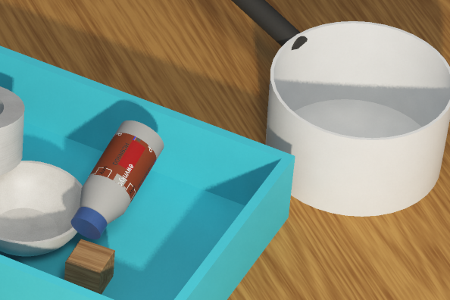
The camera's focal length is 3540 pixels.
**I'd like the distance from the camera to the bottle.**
I'd say 316 centimeters.

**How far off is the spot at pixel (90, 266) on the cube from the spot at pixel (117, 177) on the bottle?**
approx 8 centimeters

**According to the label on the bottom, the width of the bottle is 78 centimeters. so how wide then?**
It looks closer to 4 centimeters, so I'd double-check that 78 centimeters.

